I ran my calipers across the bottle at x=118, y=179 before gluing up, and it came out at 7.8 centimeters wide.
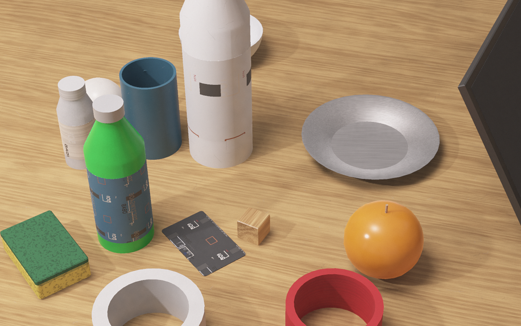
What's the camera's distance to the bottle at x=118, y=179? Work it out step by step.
True size = 7.8 cm (from the question)
Opposite edges: (88, 178), (146, 169)
Size in the image = √((146 − 88)² + (178 − 169)²) = 59 px
Focal length ≈ 960 px
Distance from the camera = focal length × true size / size in the image = 960 × 7.8 / 59 = 126.9 cm
